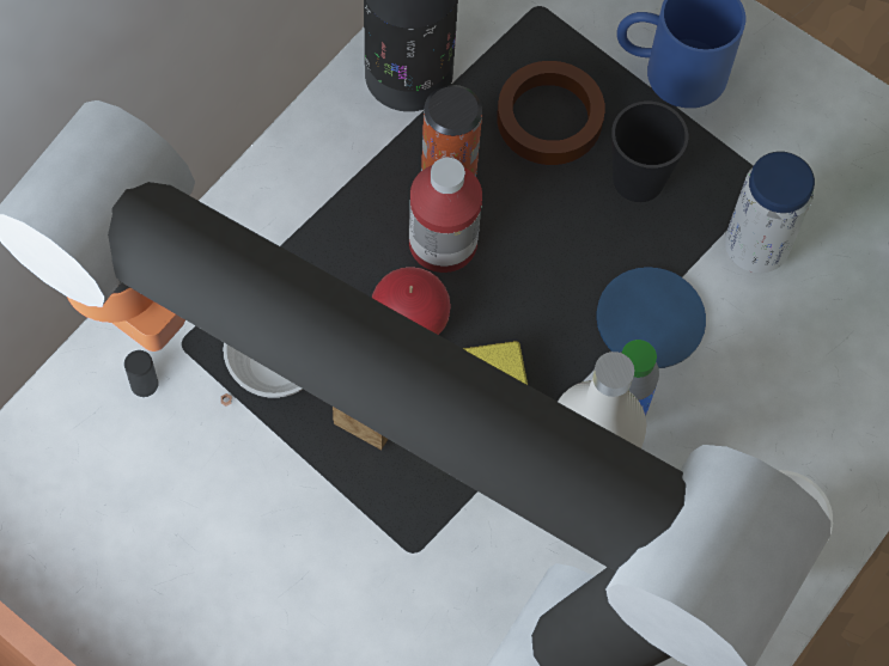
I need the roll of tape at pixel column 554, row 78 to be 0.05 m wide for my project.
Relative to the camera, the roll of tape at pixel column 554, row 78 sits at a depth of 1.94 m.
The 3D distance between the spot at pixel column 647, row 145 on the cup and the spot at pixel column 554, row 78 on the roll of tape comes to 0.12 m.
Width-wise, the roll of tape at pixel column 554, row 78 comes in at 0.1 m.
